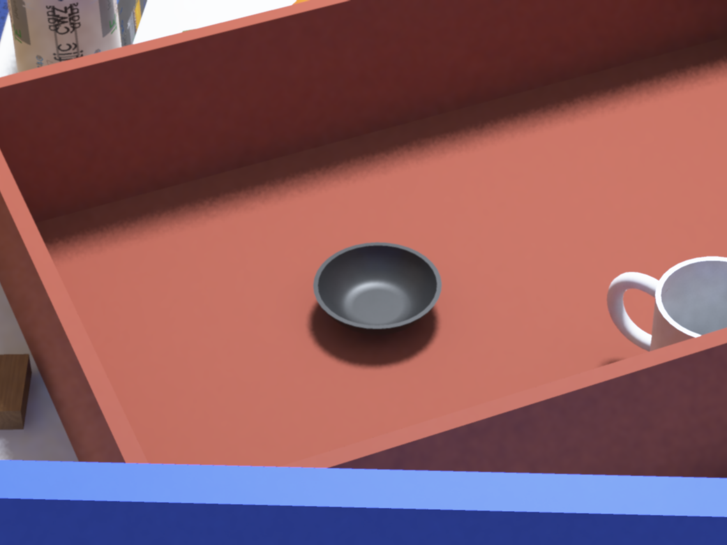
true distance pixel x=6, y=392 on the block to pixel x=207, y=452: 0.13 m
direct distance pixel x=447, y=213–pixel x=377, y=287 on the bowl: 0.09 m
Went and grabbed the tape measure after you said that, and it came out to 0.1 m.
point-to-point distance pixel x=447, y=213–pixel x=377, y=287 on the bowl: 0.1 m
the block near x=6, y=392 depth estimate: 1.48 m
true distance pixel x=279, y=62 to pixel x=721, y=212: 0.34 m
